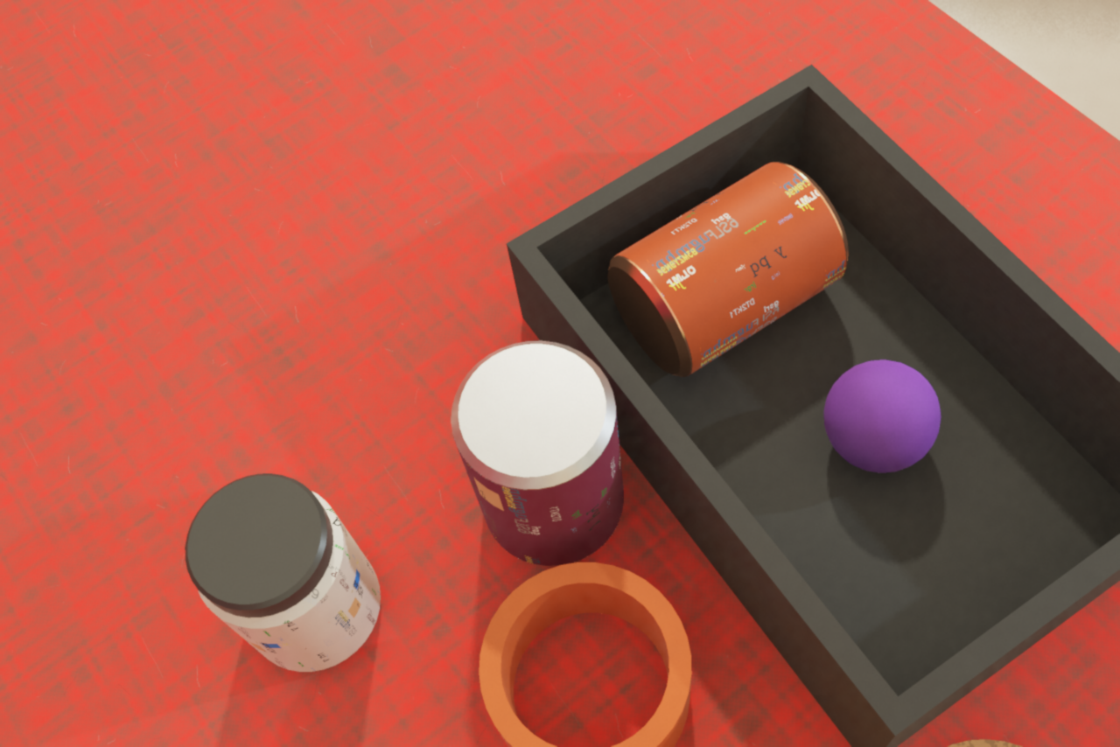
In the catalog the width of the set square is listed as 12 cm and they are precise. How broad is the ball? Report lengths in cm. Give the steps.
Depth: about 57.6 cm
Opposite edges: (842, 375), (922, 456)
Apparent size = sqrt((922 - 842)^2 + (456 - 375)^2) = 114 px
Focal length: about 1170 px
Real size = depth * apparent size / focal length = 57.6 * 114 / 1170 = 5.6 cm
